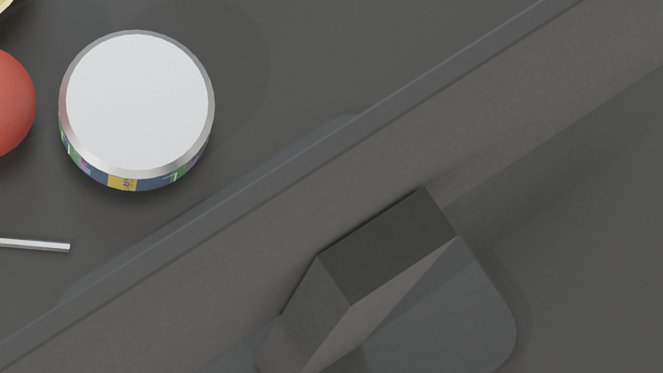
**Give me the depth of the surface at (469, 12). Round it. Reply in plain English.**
That's 115 centimeters.

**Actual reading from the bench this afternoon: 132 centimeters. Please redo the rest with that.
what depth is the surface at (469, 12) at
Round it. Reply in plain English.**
It's 132 centimeters away.

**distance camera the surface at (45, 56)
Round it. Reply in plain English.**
The depth is 127 centimeters.

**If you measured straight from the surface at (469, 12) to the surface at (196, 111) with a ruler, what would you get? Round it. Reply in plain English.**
Straight line: 21 centimeters.

